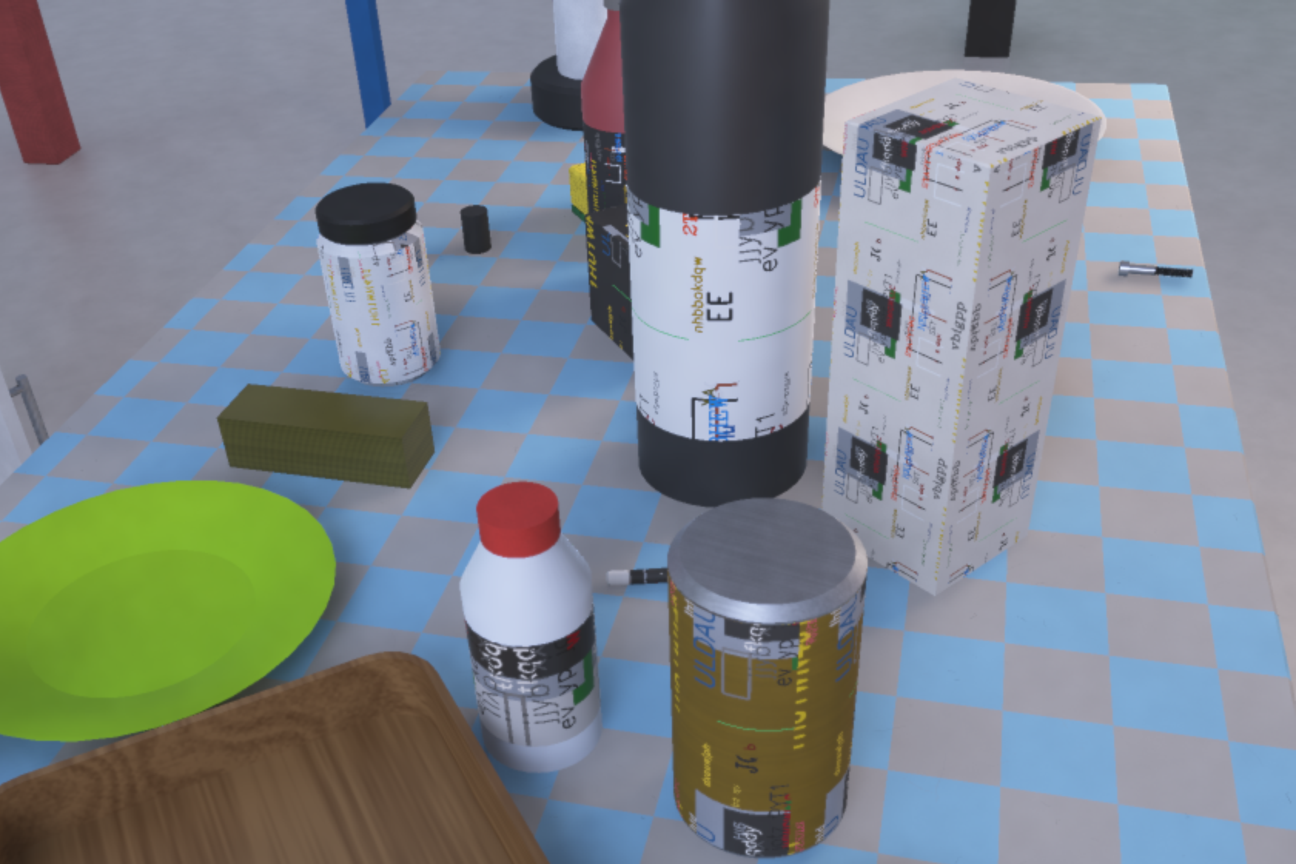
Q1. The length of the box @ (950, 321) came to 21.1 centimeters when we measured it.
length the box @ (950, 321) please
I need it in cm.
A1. 21.1

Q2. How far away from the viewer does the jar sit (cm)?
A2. 74.2

